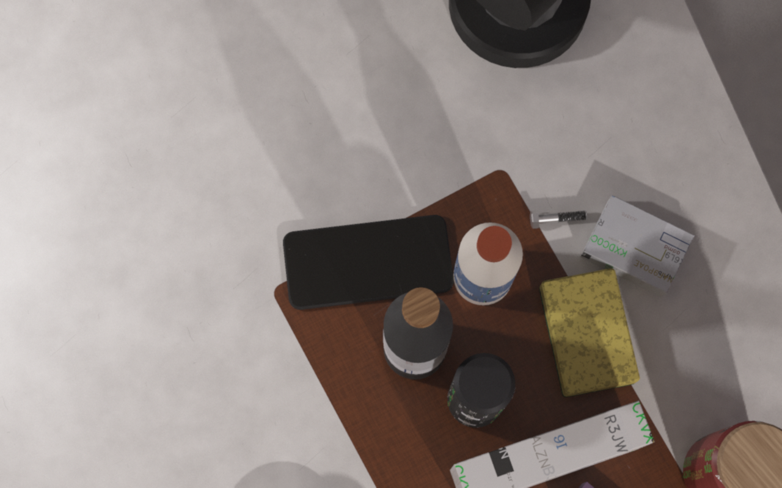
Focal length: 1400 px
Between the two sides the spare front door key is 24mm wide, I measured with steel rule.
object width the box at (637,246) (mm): 87
